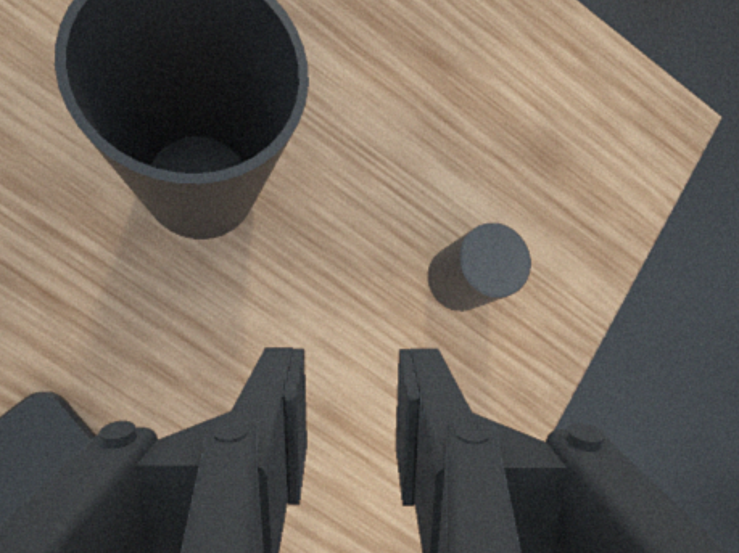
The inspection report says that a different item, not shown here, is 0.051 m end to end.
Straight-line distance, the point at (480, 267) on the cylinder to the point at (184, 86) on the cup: 0.14 m.
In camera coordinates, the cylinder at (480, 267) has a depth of 0.25 m.
